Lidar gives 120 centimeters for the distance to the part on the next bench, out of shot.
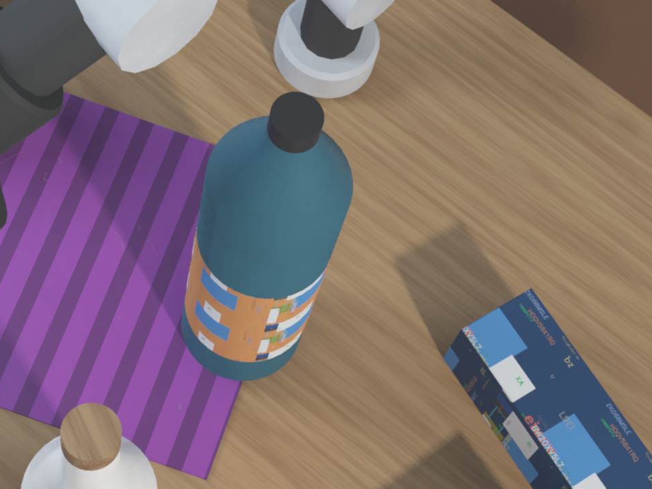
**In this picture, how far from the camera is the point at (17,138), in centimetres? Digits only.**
76.1

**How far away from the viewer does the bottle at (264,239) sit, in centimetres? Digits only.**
87.4

